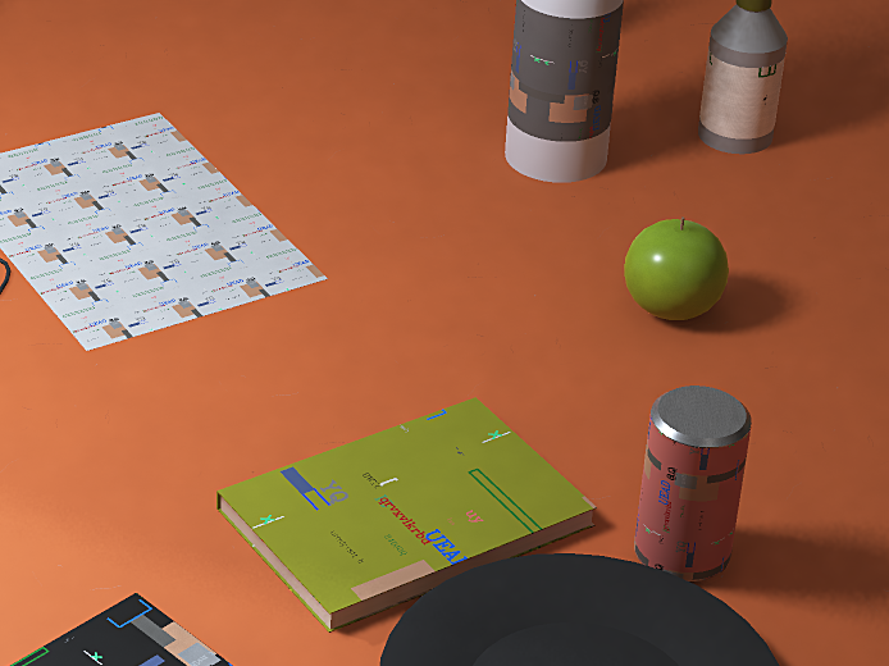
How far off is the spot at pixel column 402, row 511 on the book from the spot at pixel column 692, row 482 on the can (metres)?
Estimated: 0.21 metres.
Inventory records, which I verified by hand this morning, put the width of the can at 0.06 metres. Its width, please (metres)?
0.06 metres, as you mentioned.
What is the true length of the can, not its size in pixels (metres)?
0.12 metres end to end.
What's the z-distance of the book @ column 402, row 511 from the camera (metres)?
The depth is 1.53 metres.
